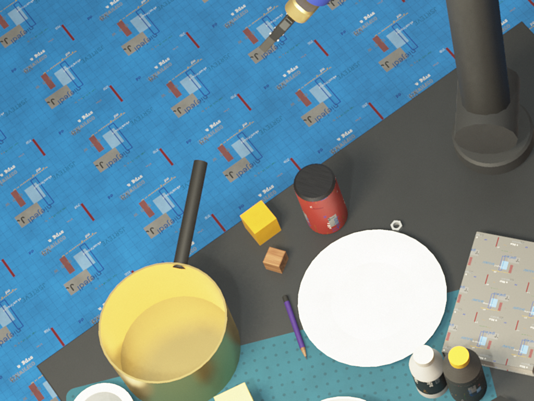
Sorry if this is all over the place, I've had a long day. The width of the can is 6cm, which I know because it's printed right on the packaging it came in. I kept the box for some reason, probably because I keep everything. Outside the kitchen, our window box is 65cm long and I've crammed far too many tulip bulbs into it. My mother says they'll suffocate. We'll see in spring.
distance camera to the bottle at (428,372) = 316cm
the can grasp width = 6cm
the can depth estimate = 328cm
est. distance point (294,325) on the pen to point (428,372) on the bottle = 24cm
